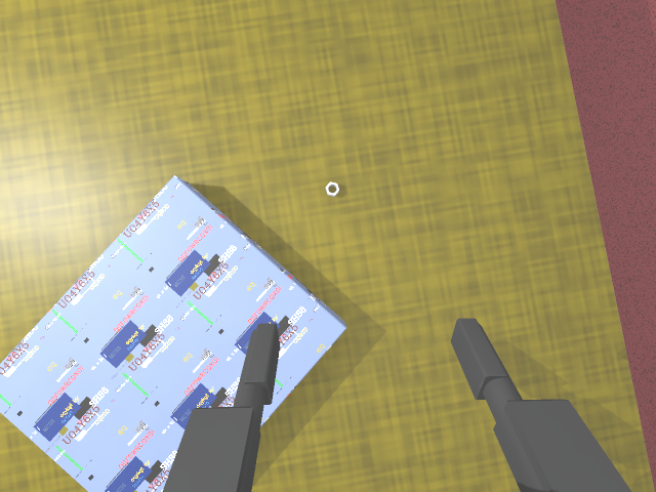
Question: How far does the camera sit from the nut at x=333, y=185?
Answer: The depth is 23.8 centimeters.

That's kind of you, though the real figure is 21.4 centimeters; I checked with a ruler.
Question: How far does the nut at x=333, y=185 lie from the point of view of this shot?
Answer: No need to estimate: it's 21.4 centimeters.

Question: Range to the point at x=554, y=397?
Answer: 21.6 centimeters from the camera.

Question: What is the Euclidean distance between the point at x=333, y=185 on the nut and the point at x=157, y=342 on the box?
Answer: It comes to 15.2 centimeters.

